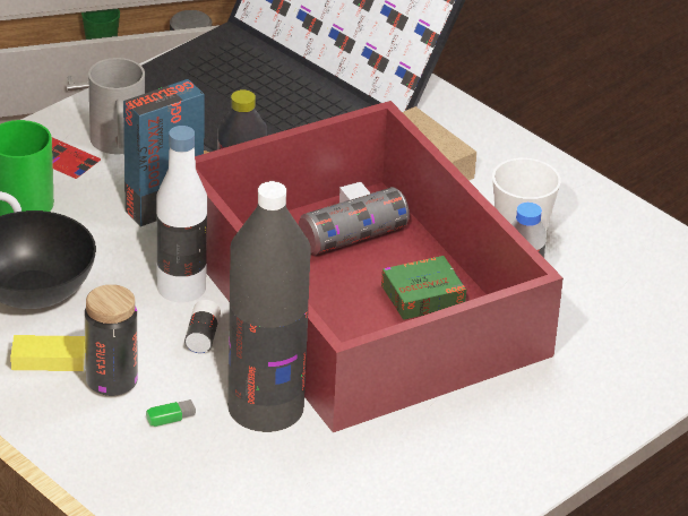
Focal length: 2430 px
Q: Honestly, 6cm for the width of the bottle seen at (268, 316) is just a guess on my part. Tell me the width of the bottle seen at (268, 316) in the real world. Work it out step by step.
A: Distance ≈ 267.8 cm
Edge pixels: (230, 305), (307, 308)
Apparent span = √((307 − 230)² + (308 − 305)²) = 77 px
Physical span = distance × apparent span ÷ focal length = 267.8 × 77 ÷ 2430 = 8.5 cm
